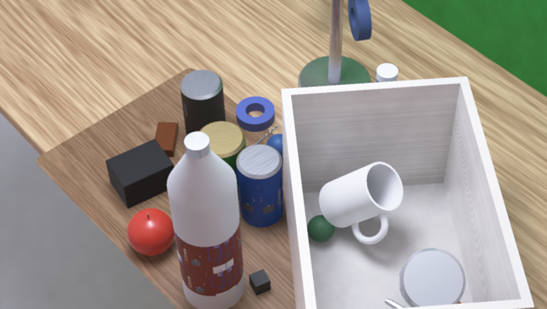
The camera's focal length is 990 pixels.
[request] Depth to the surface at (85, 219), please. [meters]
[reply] The depth is 2.63 m.
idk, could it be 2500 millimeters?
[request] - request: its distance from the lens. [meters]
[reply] Its depth is about 2.63 m.
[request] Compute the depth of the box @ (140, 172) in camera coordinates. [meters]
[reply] Approximately 1.5 m.
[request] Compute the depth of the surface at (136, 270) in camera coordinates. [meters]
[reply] Estimated at 2.52 m.
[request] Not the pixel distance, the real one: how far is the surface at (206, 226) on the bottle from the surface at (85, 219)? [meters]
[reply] Close to 1.45 m.
